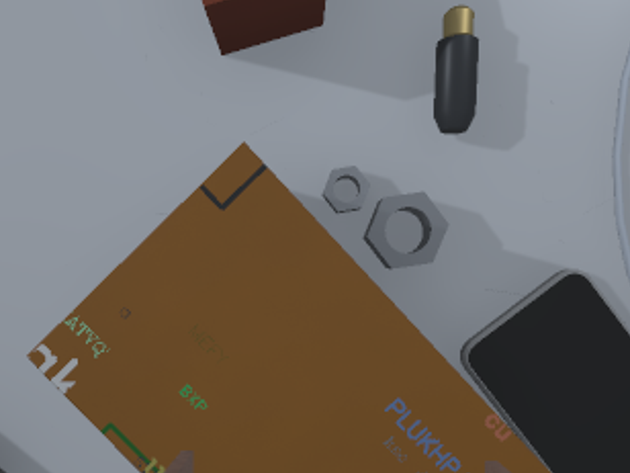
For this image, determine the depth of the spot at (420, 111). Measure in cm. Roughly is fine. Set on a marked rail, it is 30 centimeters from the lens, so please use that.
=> 30 centimeters
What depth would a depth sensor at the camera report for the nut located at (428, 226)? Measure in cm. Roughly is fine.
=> 28 centimeters
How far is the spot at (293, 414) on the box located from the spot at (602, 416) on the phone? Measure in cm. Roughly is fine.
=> 18 centimeters
